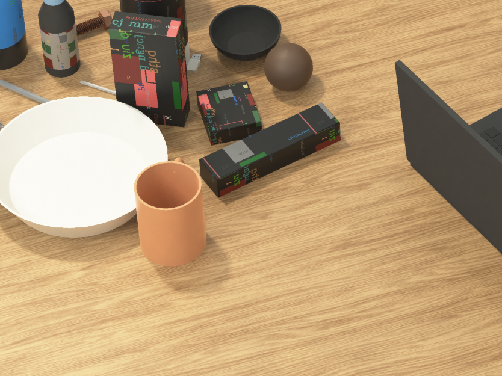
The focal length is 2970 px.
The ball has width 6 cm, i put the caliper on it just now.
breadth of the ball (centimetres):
6
